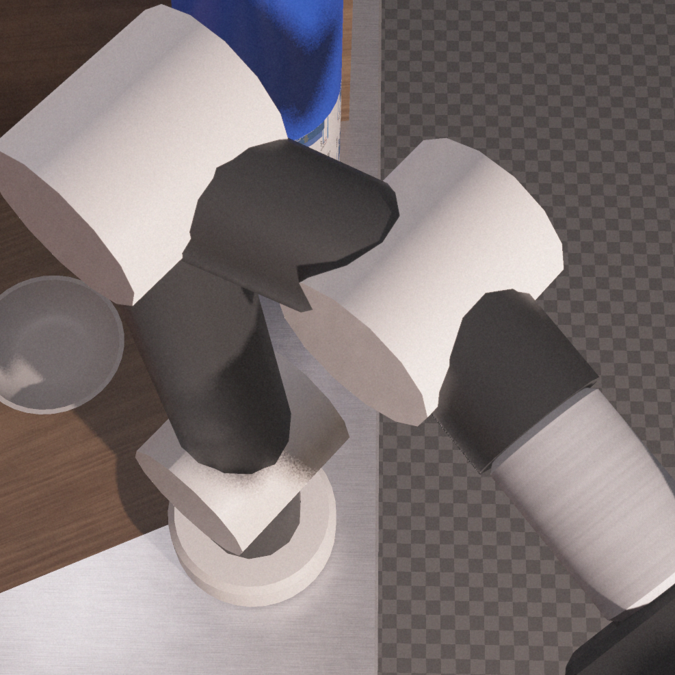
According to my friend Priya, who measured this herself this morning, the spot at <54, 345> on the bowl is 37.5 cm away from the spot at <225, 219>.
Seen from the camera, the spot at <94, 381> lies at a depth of 79.2 cm.
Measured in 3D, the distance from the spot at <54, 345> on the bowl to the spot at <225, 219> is 37.5 cm.
